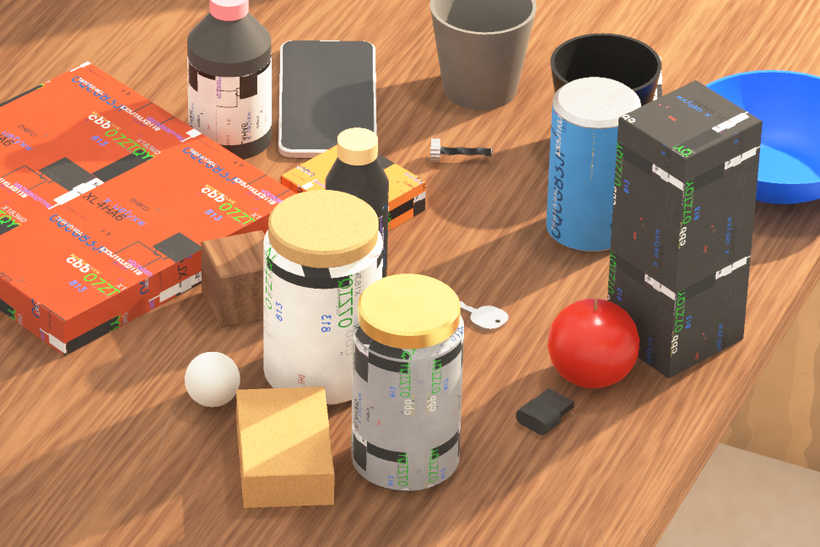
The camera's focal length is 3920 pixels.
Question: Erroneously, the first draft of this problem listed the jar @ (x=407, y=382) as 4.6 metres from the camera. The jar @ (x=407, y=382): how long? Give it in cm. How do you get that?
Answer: Depth ≈ 273.3 cm
Opposite edges: (405, 491), (409, 274)
Apparent size = sqrt((409 - 405)^2 + (491 - 274)^2) = 217 px
Real size = depth * apparent size / focal length = 273.3 * 217 / 3920 = 15.1 cm
